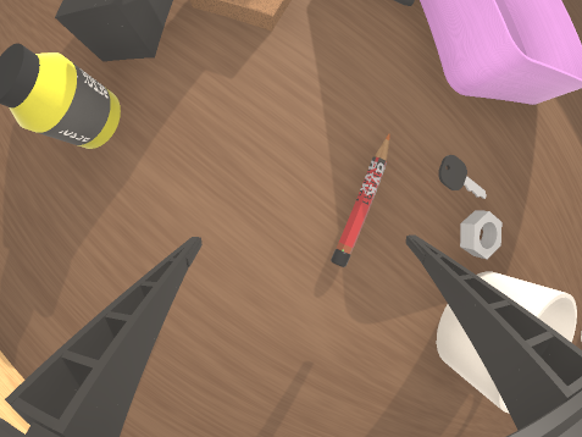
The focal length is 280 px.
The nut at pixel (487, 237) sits 18.5cm from the camera.
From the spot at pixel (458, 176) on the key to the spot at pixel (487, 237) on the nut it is 5.7cm.
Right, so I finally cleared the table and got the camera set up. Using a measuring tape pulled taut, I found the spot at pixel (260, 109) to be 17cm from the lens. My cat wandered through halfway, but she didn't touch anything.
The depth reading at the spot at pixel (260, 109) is 17cm.
